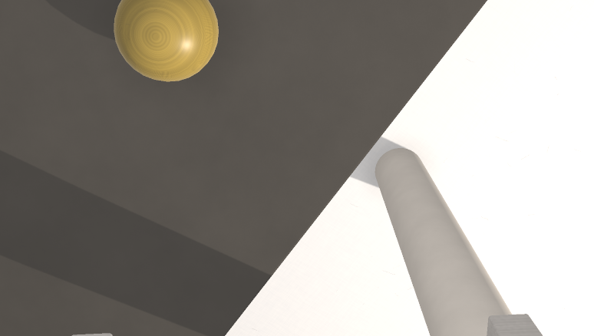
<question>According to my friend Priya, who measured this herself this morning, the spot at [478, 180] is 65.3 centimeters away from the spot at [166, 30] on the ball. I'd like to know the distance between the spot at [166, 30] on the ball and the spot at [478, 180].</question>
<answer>I get 65.3 centimeters.</answer>
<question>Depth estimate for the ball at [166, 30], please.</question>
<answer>27 centimeters.</answer>
